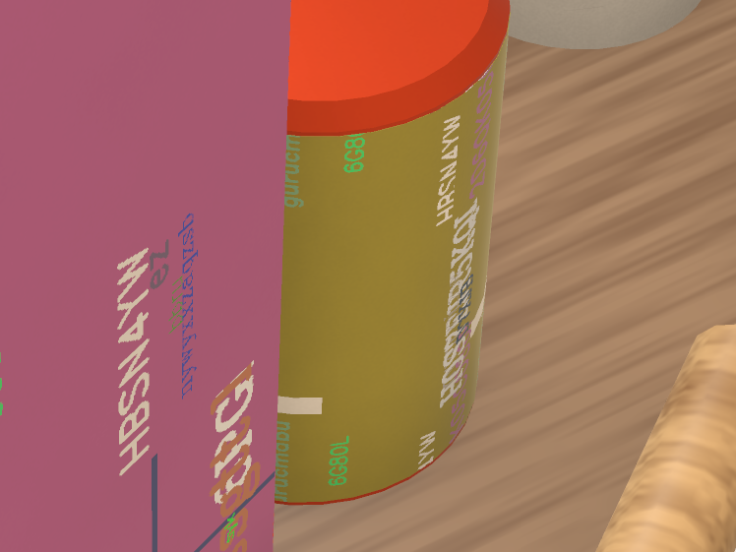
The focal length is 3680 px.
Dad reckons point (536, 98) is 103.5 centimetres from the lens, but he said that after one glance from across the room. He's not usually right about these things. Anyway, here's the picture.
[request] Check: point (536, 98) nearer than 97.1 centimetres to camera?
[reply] Yes.
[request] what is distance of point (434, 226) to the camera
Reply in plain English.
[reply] Somewhere near 69.4 centimetres.
